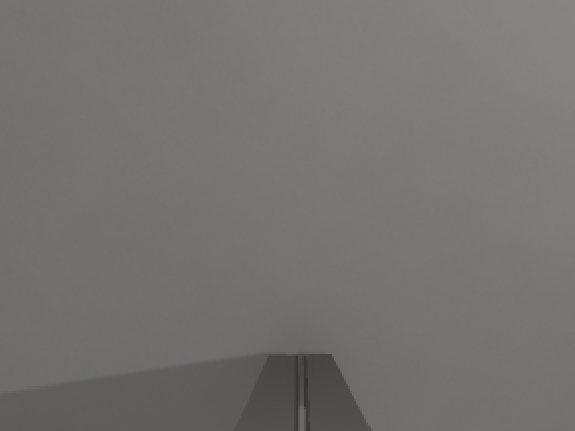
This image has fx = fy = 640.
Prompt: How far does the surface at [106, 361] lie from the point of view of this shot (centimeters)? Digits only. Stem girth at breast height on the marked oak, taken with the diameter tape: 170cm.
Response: 13.5

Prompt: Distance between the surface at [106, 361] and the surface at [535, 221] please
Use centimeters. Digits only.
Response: 8.9

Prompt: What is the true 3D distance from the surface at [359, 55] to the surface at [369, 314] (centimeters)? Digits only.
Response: 5.1

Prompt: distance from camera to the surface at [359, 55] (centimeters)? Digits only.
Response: 10.9

